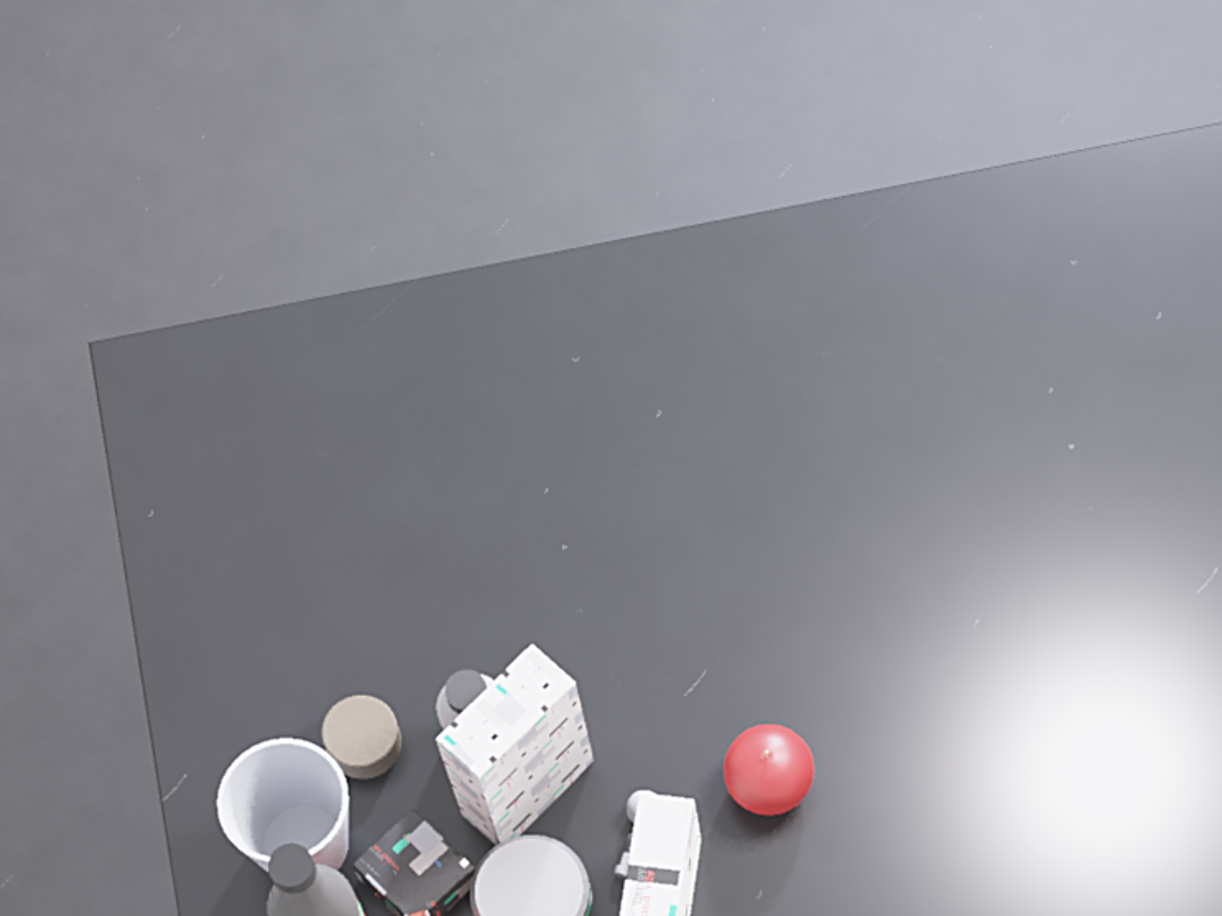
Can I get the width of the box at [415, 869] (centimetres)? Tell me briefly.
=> I'd estimate 7 cm.
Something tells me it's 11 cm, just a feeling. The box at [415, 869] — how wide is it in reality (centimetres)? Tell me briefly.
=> My estimate is 7 cm.
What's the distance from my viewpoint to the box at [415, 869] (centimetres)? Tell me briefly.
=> The box at [415, 869] sits about 277 cm away.
